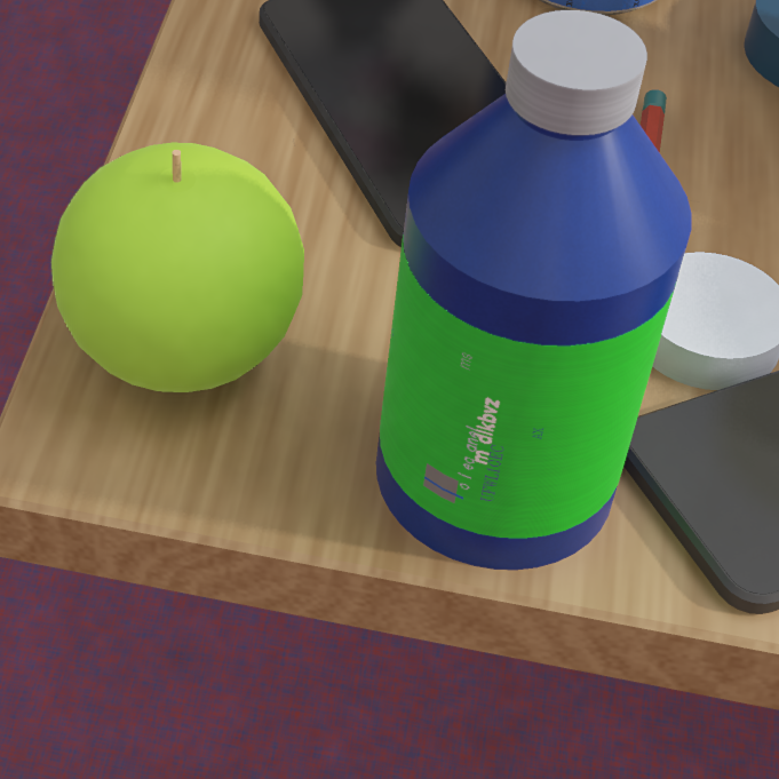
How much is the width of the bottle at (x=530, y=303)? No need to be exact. roughly 7 centimeters
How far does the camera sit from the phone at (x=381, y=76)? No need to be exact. roughly 61 centimeters
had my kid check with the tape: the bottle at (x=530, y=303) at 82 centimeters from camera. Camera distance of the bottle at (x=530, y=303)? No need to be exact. 82 centimeters
